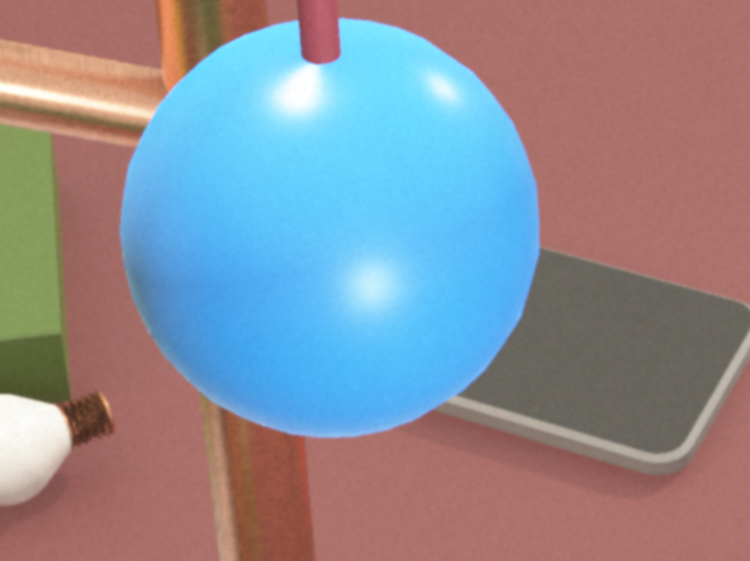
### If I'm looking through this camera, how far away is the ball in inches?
10.6 inches

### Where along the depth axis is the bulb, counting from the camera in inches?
33.7 inches

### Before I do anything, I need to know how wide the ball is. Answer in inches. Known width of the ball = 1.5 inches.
1.5 inches

